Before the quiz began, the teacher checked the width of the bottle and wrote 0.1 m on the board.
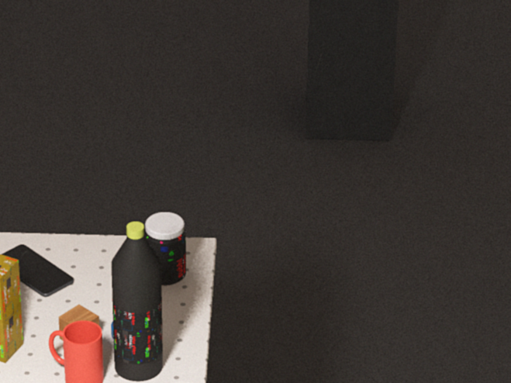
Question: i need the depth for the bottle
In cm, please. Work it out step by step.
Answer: Physical size = 10.0 cm (your figure)
Endpoints: (113, 302), (161, 300)
Apparent size = √((161 − 113)² + (302 − 300)²) = 48 px
Focal length ≈ 2360 px
Depth = focal length × physical size / apparent size = 2360 × 10.0 / 48 = 491.7 cm
